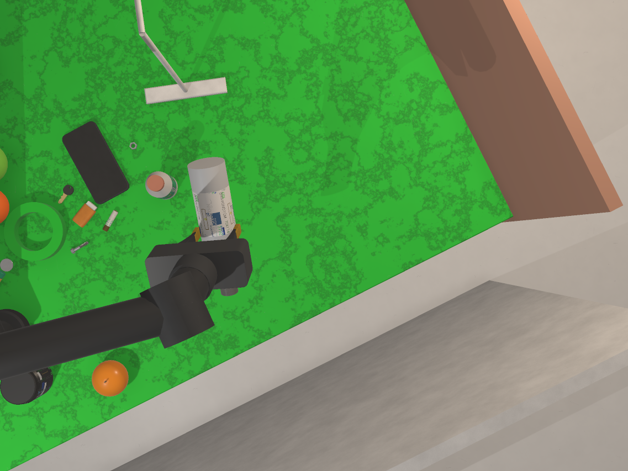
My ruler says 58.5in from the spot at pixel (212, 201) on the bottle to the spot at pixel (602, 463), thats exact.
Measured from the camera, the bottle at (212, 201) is 47.5in away.
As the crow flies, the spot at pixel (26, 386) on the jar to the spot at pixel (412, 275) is 42.8in.
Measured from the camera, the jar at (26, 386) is 55in away.
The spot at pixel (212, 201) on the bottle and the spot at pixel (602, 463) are 58.5in apart.
